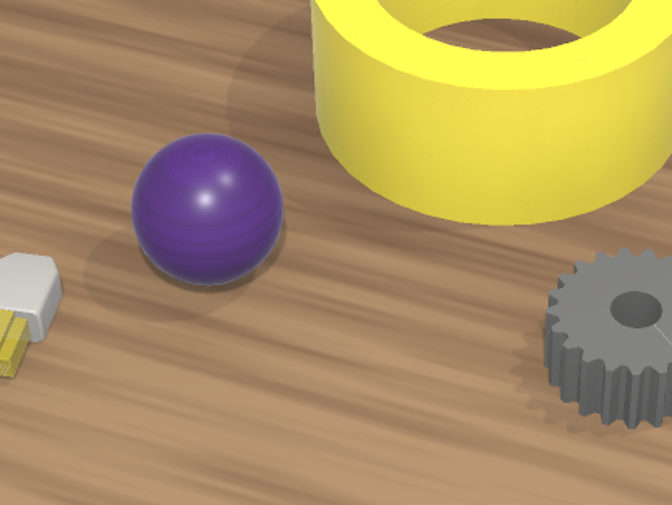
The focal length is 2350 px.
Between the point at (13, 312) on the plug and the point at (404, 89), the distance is 116mm.
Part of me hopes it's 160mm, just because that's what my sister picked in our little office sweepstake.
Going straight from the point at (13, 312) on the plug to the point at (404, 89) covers 116mm.
